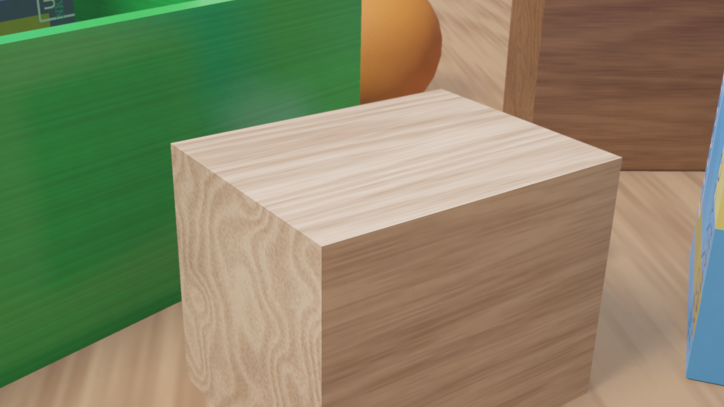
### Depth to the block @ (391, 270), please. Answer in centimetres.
15.1 centimetres

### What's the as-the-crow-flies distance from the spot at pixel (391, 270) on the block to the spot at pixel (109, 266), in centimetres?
9 centimetres

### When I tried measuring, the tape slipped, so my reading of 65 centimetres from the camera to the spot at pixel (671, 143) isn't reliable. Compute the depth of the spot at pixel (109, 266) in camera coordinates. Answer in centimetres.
21.3 centimetres

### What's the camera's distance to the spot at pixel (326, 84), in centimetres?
25.6 centimetres

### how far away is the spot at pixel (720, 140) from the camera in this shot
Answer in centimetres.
21.6 centimetres

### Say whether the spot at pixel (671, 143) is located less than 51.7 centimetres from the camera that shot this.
yes

